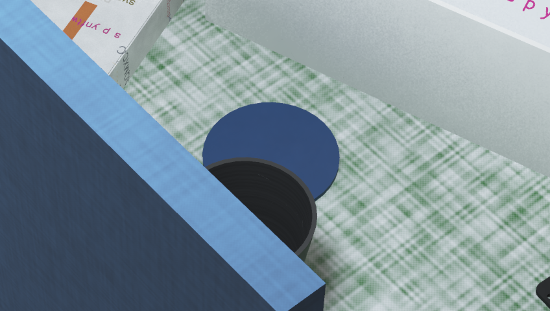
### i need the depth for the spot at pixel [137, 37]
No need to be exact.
119 centimetres

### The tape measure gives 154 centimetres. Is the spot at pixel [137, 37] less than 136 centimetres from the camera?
No

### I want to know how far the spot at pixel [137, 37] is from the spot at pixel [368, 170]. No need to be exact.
25 centimetres

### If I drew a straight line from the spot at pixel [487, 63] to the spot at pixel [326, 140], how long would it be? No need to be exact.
17 centimetres

